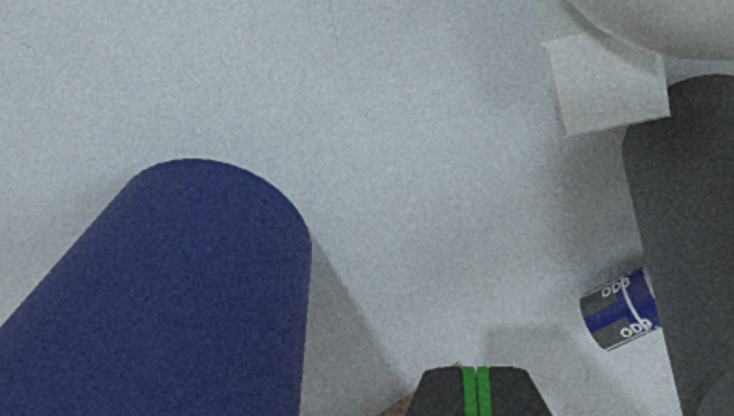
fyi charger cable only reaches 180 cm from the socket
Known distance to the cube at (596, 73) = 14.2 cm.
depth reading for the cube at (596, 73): 14.2 cm
